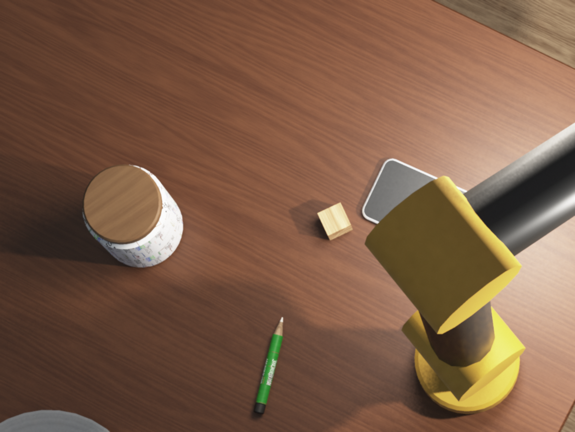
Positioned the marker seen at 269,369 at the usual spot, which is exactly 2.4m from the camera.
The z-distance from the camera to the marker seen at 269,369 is 2.4m.
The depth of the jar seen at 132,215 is 2.3m.
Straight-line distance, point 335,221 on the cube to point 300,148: 0.1m.
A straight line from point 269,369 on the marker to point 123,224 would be 0.2m long.
